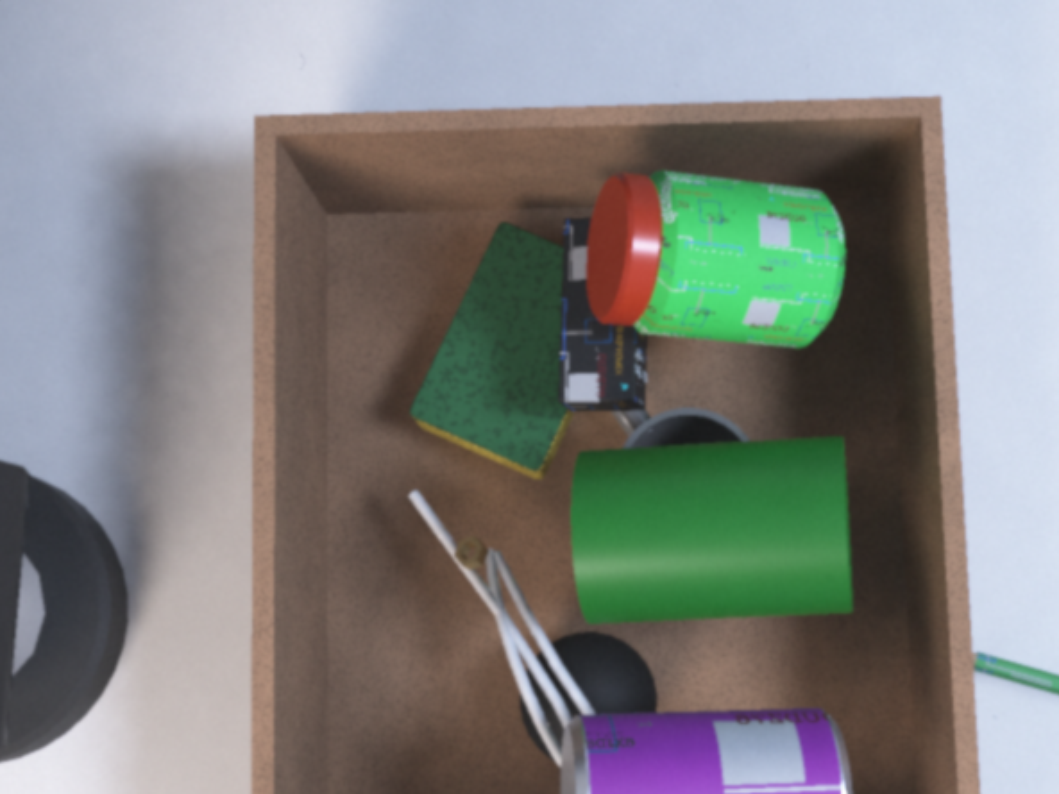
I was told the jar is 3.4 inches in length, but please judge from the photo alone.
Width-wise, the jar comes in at 2.6 inches.
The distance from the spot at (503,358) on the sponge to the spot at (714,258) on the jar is 6 inches.
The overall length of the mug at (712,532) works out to 4.3 inches.
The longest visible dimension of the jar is 4.3 inches.
